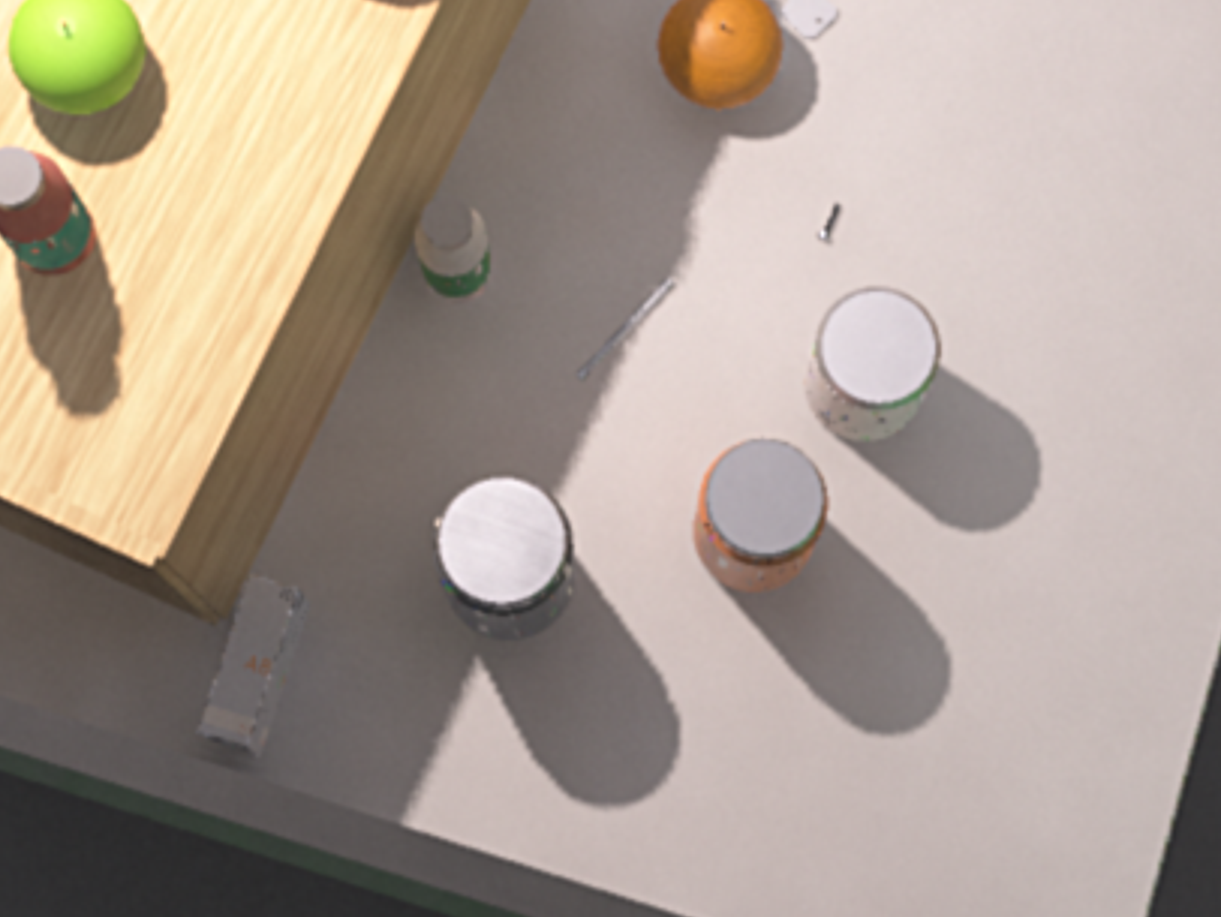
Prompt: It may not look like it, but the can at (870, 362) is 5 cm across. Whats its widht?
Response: 5 cm

